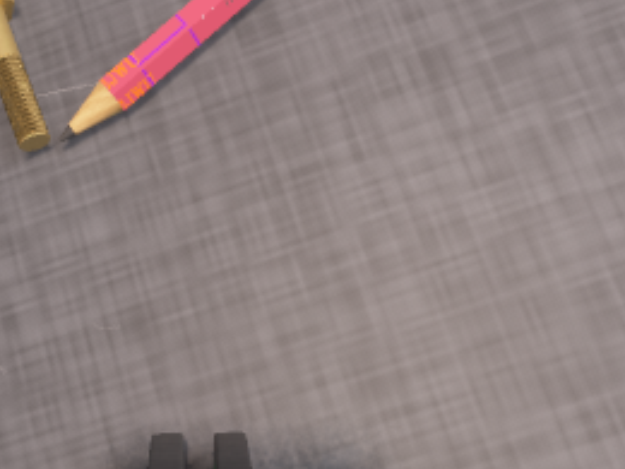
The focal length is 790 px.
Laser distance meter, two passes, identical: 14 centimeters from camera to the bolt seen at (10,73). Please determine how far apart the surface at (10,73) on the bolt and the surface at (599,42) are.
Straight line: 10.5 centimeters.

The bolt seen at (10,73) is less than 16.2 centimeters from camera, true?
Yes

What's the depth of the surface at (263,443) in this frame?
The depth is 13 centimeters.

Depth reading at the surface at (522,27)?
Depth: 14.7 centimeters.

